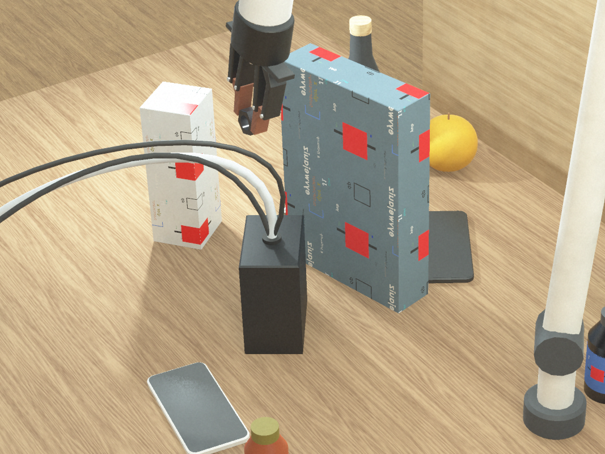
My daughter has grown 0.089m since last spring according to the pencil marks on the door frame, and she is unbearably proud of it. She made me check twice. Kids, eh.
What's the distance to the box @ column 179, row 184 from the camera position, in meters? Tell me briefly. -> The depth of the box @ column 179, row 184 is 2.08m.
